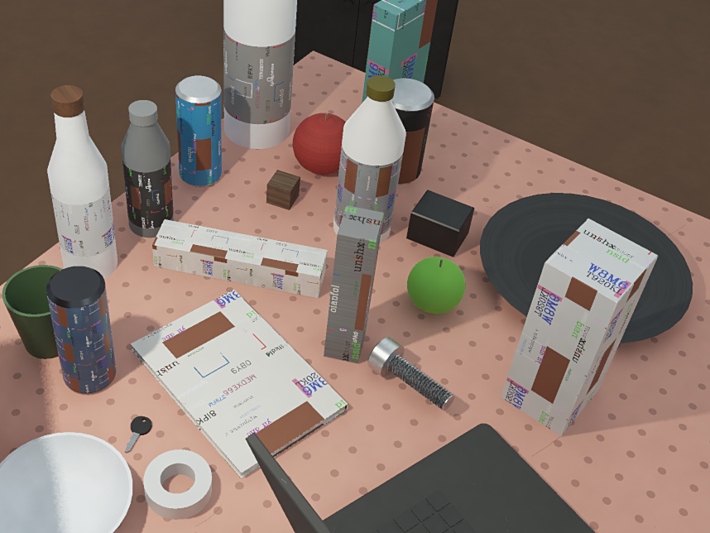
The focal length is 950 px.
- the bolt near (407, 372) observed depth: 0.961 m
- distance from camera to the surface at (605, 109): 2.858 m
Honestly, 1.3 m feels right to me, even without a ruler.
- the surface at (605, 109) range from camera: 2.858 m
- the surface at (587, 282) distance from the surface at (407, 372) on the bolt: 0.219 m
